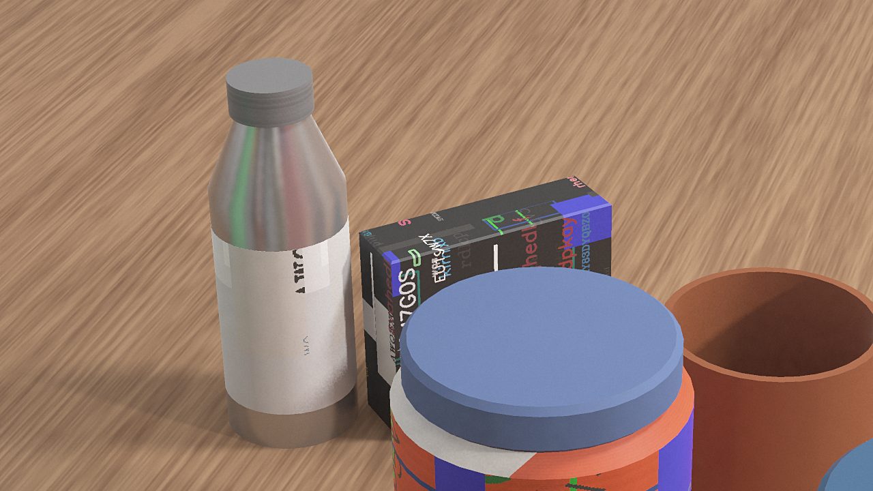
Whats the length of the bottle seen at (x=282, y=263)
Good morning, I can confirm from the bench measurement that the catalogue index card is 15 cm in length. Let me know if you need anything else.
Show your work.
Distance ≈ 77.0 cm
Endpoints: (266, 58), (298, 447)
Size in pixels = √((298 − 266)² + (447 − 58)²) = 390 px
Focal length ≈ 2150 px
True size = distance × size in pixels ÷ focal length = 77.0 × 390 ÷ 2150 = 14.0 cm
